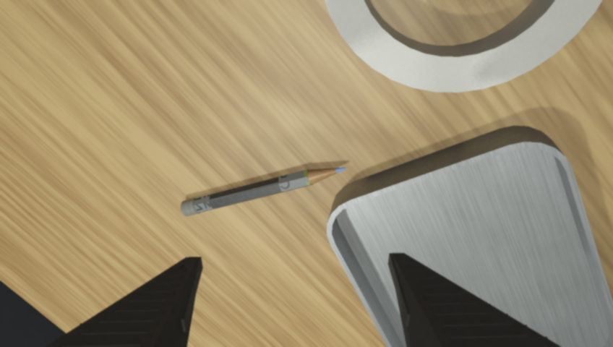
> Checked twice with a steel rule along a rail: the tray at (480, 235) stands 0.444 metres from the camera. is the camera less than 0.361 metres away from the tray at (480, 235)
no
